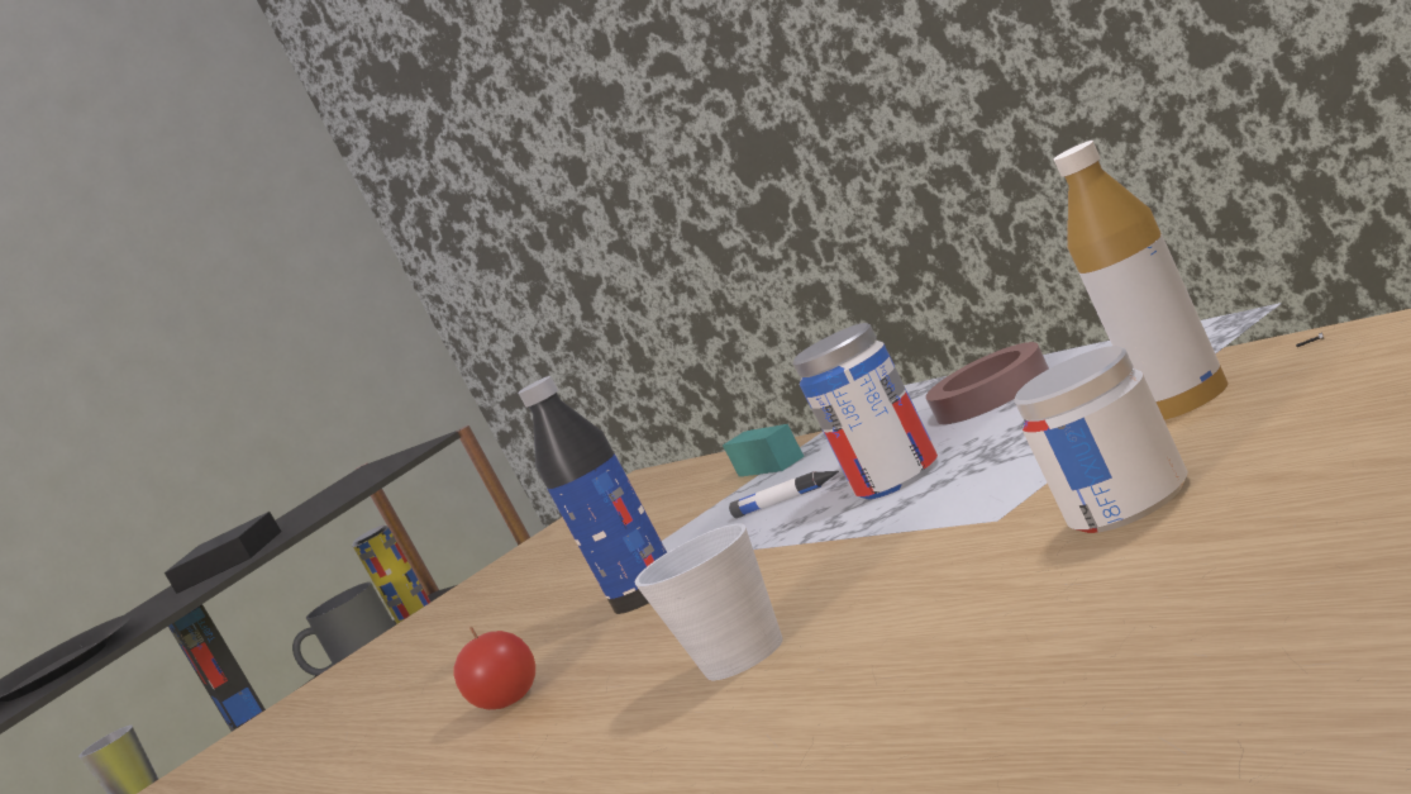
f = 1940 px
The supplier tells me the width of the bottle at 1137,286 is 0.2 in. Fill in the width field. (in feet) Roughly 0.2 feet. The 0.2 in figure must have the wrong number or unit.
